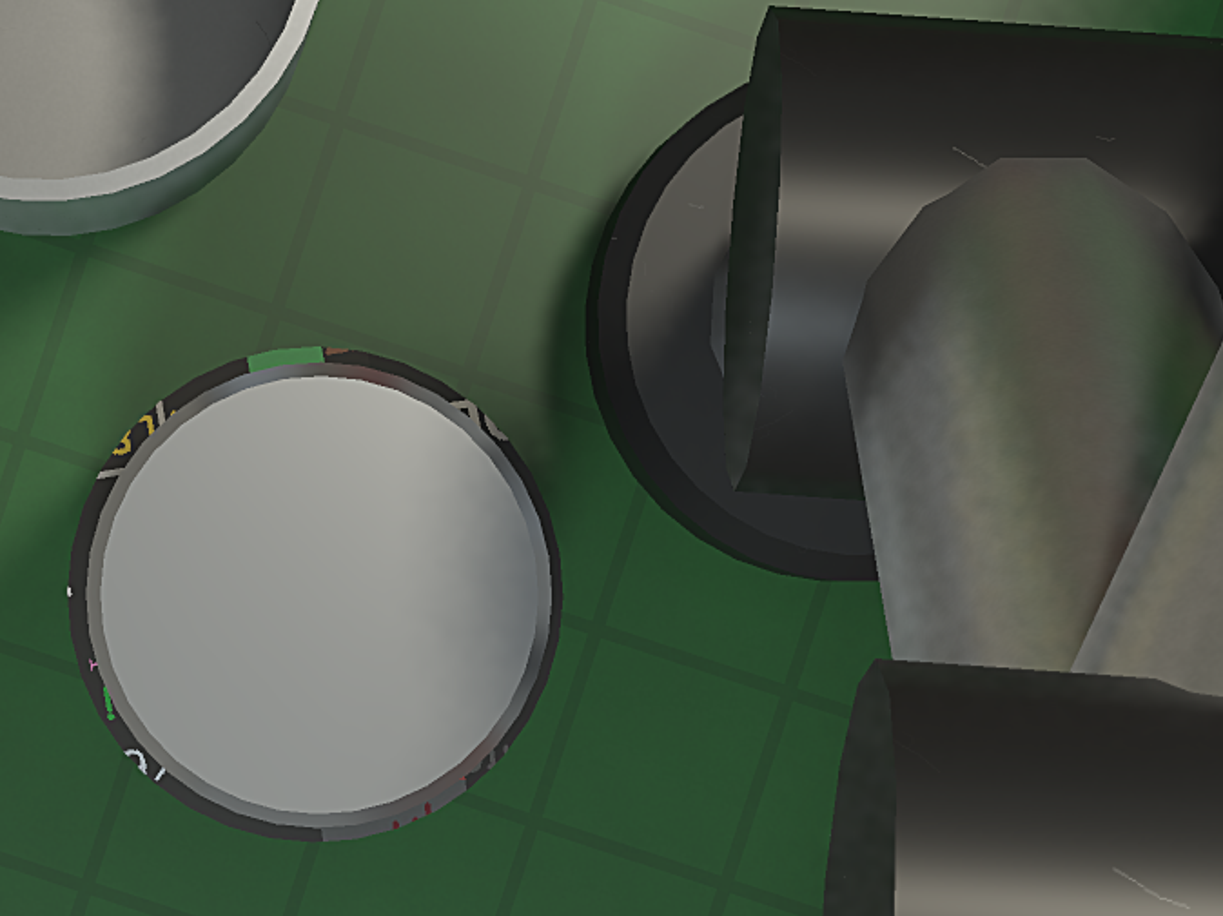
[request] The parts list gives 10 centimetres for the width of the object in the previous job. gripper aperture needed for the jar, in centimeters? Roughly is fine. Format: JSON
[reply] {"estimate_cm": 7}
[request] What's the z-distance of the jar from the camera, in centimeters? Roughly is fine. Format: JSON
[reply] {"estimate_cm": 85}
